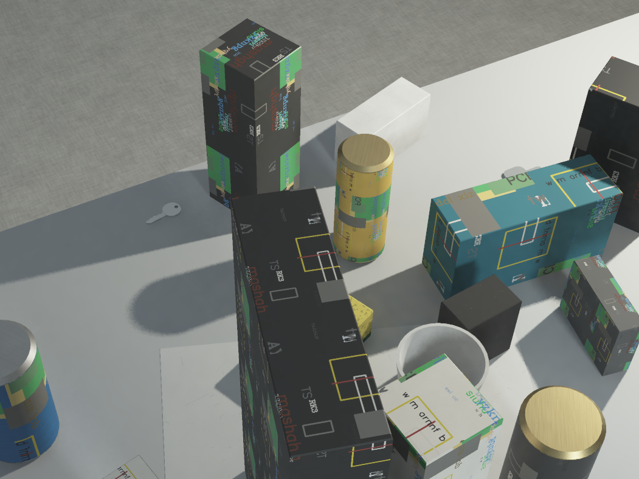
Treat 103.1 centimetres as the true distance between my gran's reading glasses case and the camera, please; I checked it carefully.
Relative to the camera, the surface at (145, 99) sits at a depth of 221.7 centimetres.
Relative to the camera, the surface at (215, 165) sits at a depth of 107.1 centimetres.
